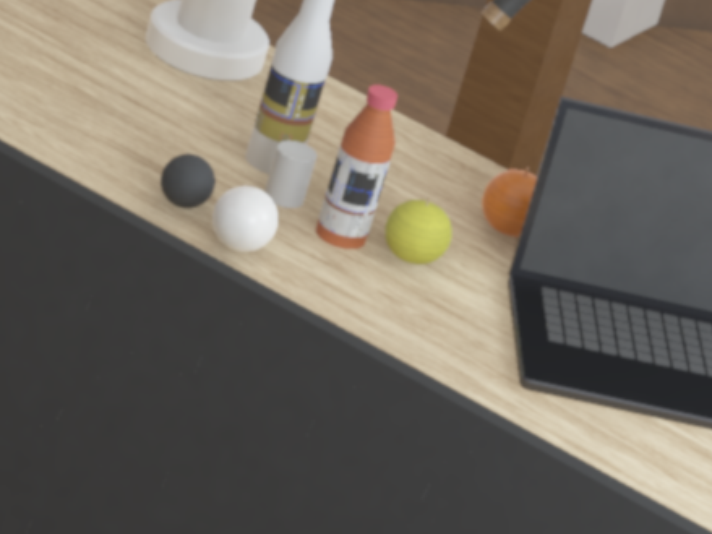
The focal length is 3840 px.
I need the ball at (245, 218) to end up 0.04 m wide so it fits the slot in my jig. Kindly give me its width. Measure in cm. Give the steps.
Distance ≈ 390.1 cm
Edge pixels: (213, 219), (276, 219)
Span in the image = 276 - 213 = 63 px
True span = distance · span in the image / focal length = 390.1 · 63 / 3840 = 6.4 cm
